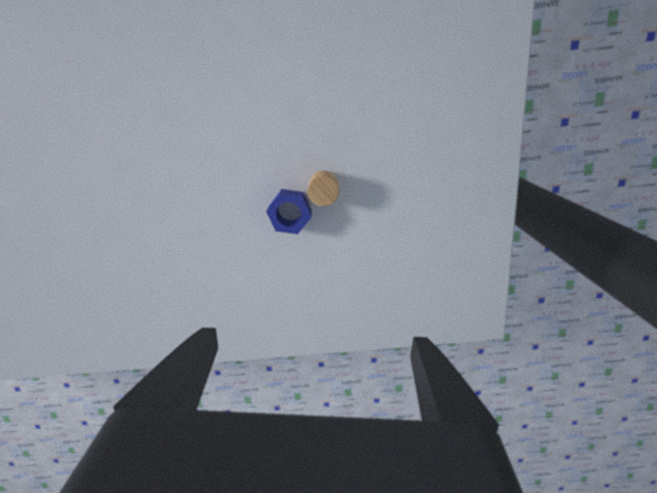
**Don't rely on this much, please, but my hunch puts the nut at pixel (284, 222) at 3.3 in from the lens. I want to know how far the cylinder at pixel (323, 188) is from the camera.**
Approx. 13.8 in

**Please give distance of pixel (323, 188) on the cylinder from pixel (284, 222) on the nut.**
Approx. 2.2 in

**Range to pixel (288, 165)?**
Approx. 14.5 in

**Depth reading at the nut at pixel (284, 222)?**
Approx. 14.9 in

